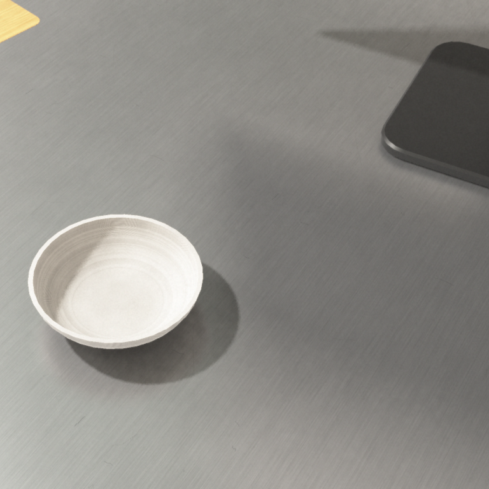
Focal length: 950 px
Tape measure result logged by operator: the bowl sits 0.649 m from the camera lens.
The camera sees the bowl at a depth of 0.649 m.
